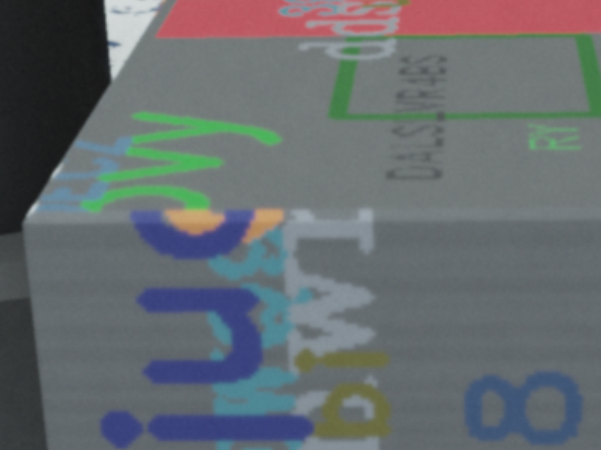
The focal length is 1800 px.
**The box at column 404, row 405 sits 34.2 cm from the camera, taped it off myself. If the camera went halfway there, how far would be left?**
17.1 cm.

